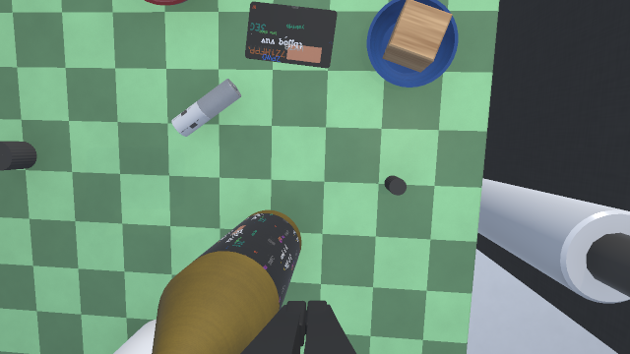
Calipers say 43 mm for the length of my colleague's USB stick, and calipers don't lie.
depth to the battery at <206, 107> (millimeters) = 280
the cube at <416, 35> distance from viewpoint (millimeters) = 236
